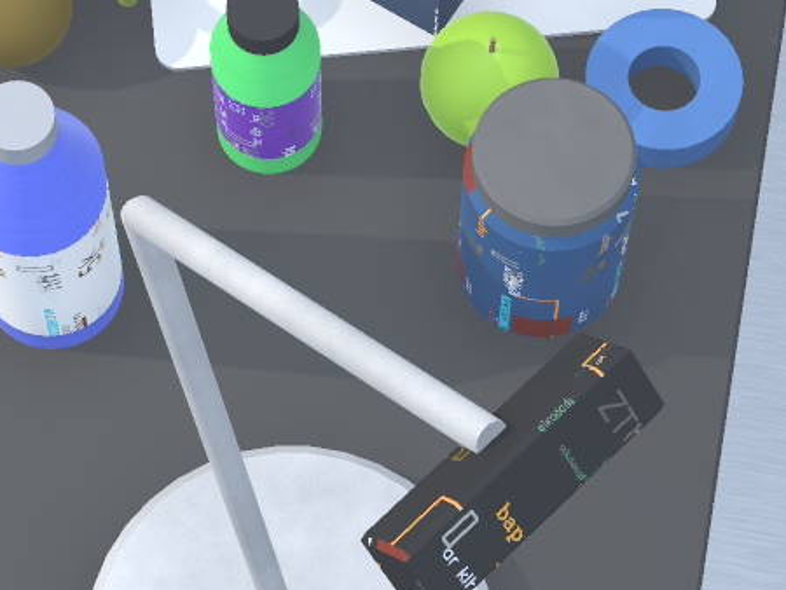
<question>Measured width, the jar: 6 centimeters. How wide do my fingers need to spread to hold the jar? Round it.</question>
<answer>6 centimeters</answer>
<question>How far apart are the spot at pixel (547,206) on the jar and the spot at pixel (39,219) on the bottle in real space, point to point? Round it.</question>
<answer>approximately 17 centimeters</answer>
